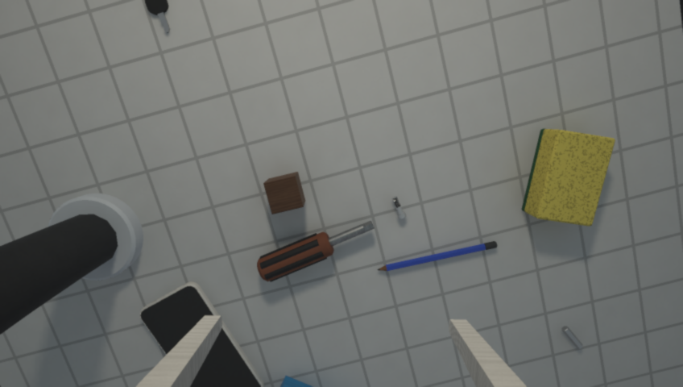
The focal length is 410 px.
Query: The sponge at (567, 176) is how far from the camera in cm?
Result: 39.8 cm.
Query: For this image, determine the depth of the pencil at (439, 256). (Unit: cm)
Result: 44.2 cm.
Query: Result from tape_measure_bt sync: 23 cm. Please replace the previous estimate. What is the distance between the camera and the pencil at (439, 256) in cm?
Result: 23 cm.
